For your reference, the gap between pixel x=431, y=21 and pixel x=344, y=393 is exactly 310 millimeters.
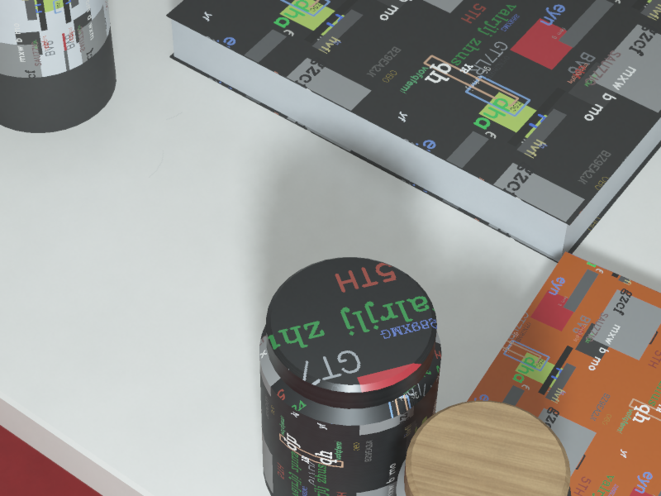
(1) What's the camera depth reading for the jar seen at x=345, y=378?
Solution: 646 millimeters from the camera.
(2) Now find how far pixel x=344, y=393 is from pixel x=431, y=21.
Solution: It comes to 310 millimeters.
